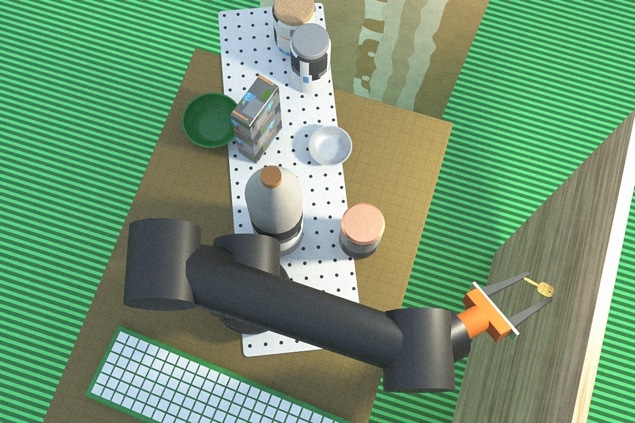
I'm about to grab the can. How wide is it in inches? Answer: 2.8 in
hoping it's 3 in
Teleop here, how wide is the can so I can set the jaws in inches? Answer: 2.8 in
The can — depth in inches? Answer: 49.8 in
